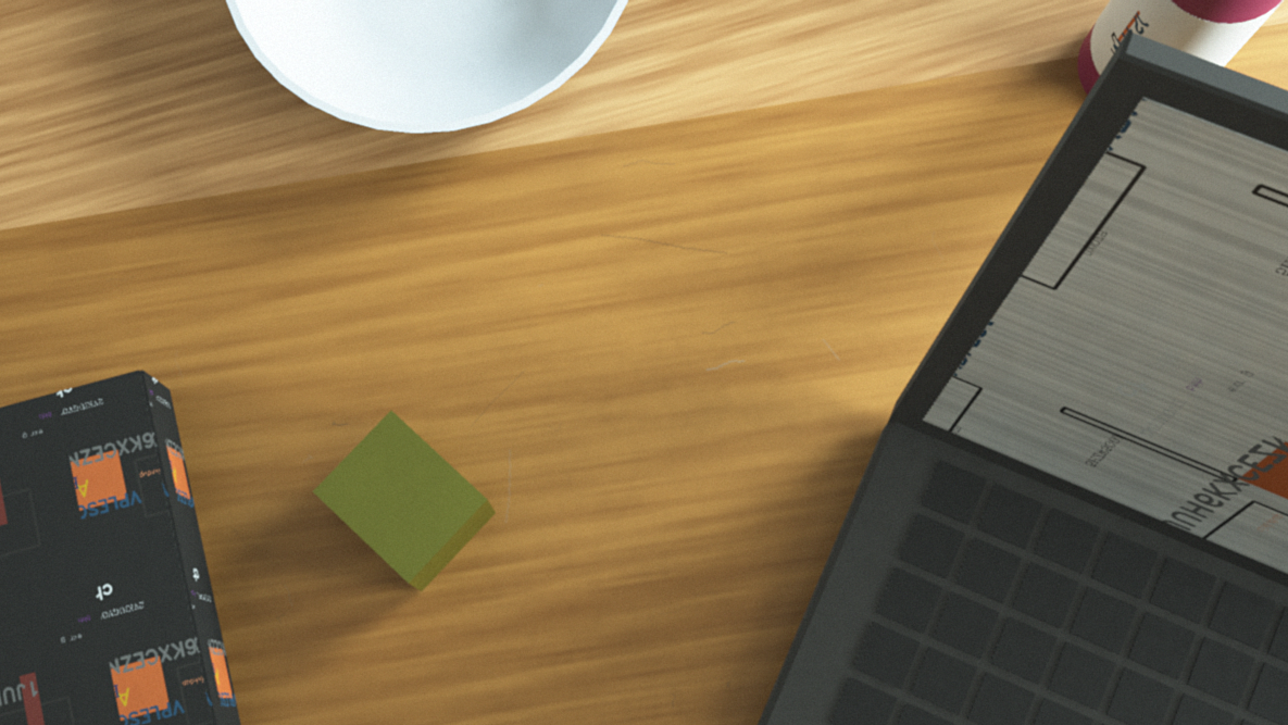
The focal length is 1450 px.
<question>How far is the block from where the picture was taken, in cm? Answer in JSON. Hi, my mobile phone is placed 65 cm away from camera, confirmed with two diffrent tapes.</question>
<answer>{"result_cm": 46}</answer>
